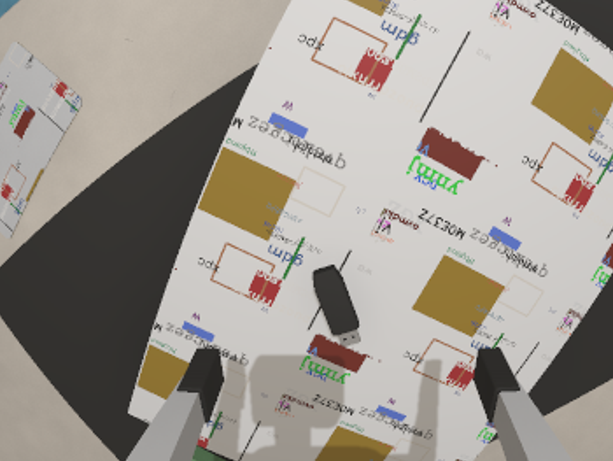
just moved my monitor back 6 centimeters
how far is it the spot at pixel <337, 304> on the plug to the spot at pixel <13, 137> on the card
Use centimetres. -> 17.5
